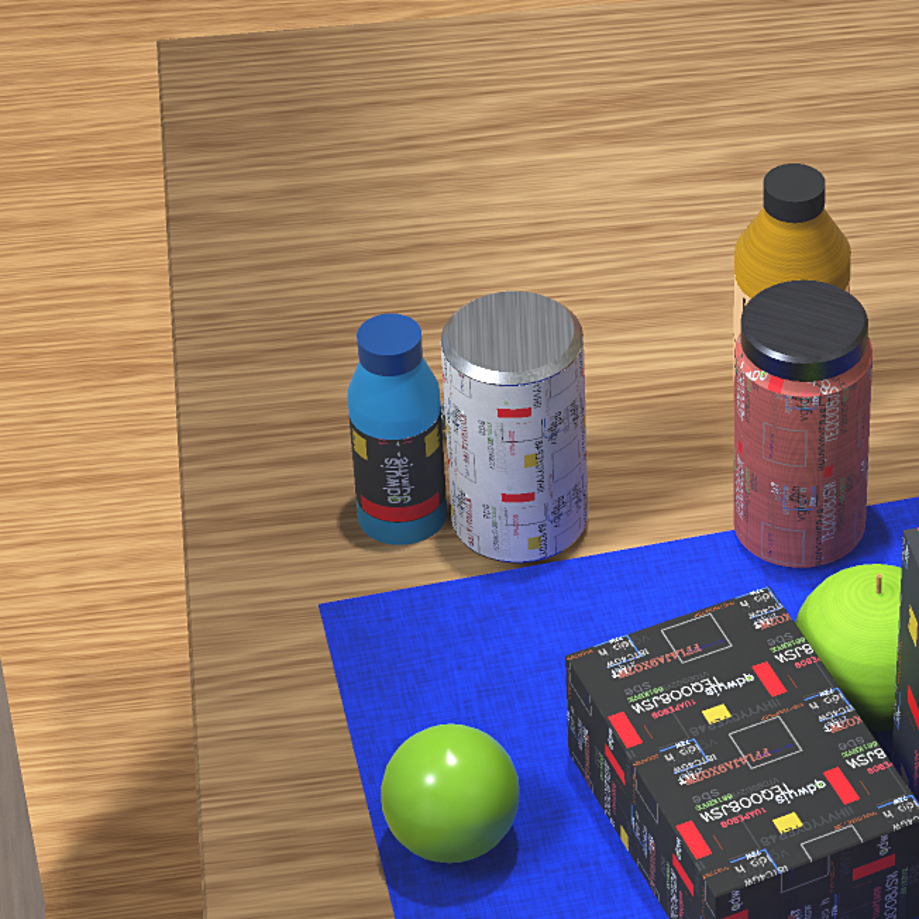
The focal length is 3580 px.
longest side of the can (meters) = 0.13
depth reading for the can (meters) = 1.66
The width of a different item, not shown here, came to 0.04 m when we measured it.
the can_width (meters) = 0.06
